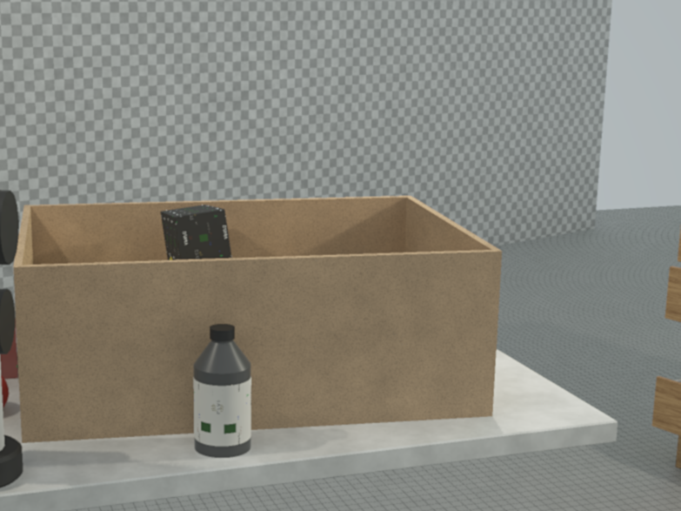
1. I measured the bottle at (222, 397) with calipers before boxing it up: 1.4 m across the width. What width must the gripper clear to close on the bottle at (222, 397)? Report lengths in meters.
About 0.07 m, going by the photo. Is 1.4 m a typo?
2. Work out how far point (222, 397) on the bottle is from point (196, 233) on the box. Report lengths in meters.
About 0.27 m.
